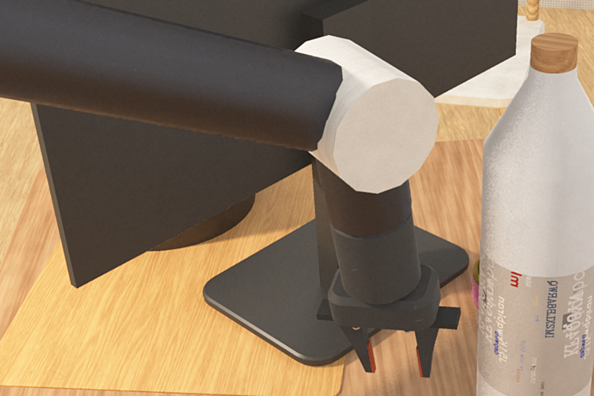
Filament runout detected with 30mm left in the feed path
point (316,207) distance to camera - 918mm
